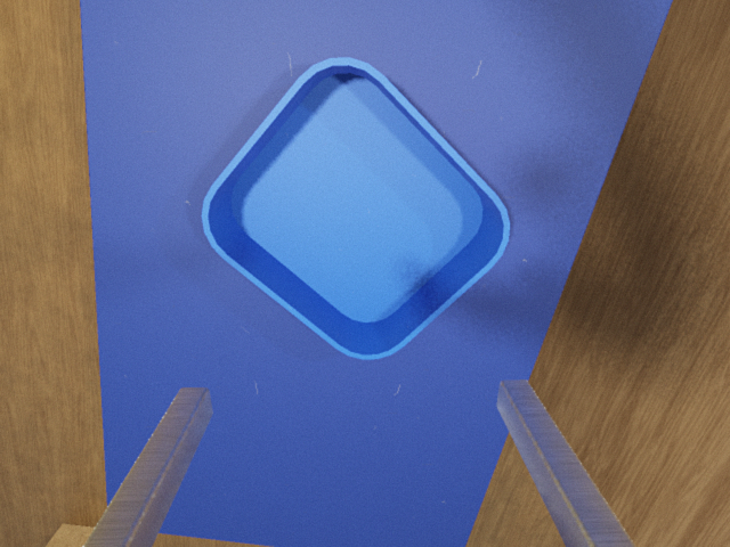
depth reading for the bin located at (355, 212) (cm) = 46
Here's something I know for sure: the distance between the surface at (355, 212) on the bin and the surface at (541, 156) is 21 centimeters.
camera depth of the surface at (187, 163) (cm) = 45
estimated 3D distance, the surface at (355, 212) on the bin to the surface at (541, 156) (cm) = 21
